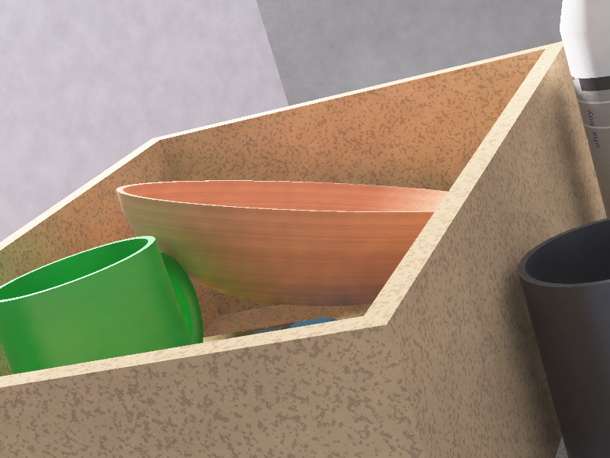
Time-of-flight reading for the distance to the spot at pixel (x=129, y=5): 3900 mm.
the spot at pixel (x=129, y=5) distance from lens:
3900 mm
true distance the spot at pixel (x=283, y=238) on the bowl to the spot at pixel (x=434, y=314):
161 mm
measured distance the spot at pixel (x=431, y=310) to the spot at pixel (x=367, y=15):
685 mm
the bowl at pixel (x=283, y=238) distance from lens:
583 mm
